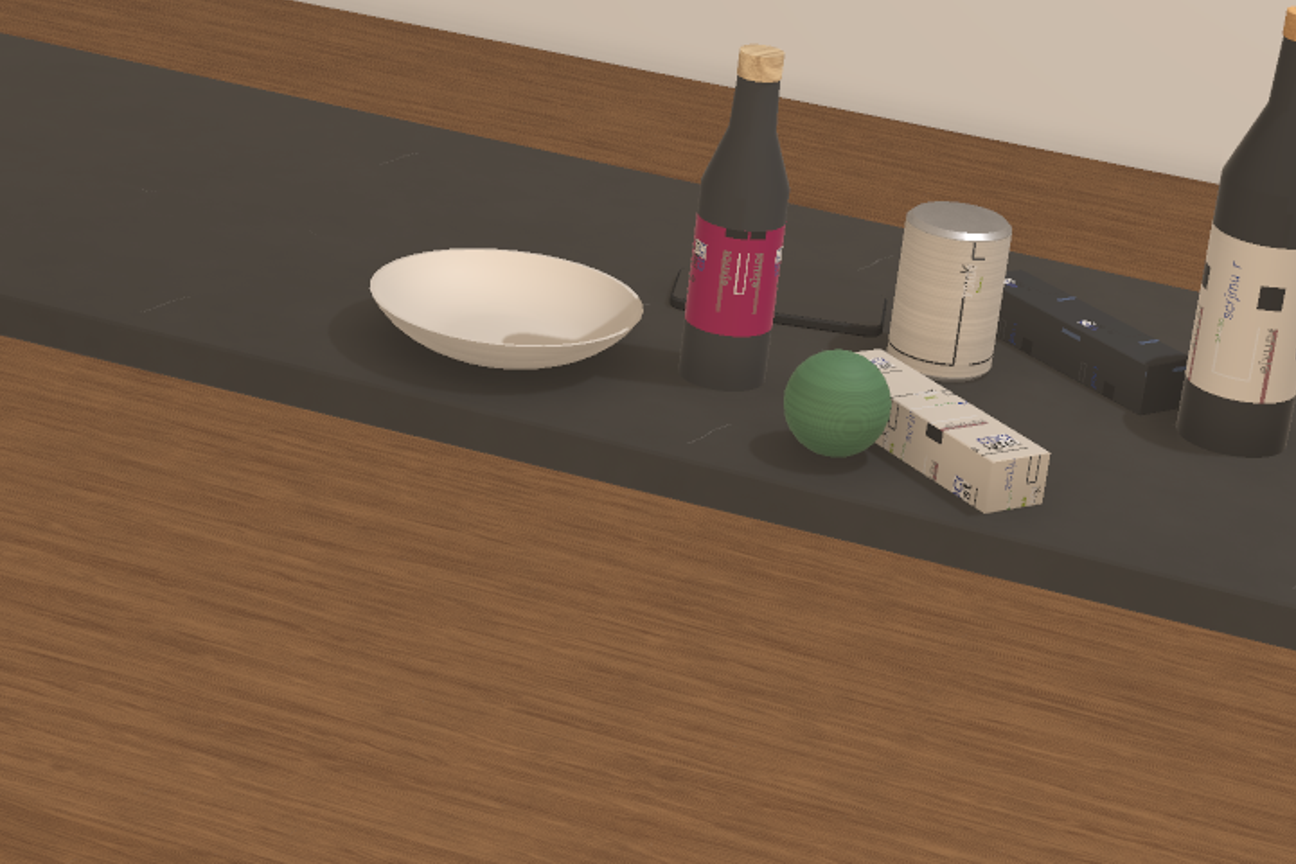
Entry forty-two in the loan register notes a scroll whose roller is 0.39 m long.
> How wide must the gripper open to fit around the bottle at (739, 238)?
approximately 0.06 m
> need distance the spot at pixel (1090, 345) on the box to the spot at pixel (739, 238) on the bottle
approximately 0.28 m
